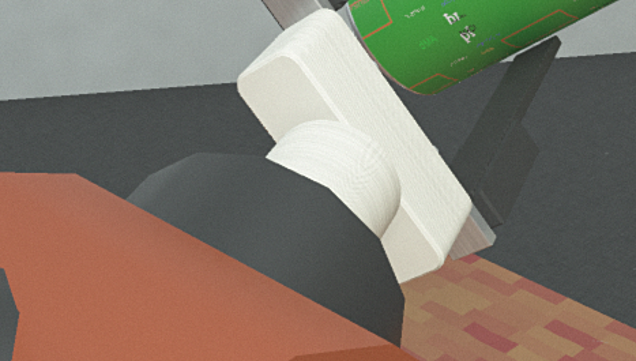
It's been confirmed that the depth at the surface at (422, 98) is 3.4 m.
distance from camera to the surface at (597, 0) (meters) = 0.593
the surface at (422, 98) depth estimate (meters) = 3.4
